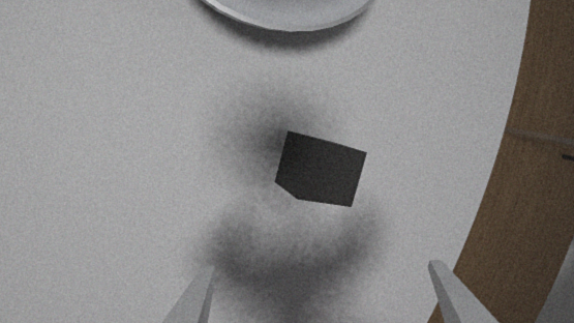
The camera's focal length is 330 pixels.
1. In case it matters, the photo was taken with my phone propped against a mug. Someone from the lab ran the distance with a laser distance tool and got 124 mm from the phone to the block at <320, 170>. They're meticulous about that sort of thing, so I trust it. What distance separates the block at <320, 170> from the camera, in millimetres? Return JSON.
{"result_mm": 124}
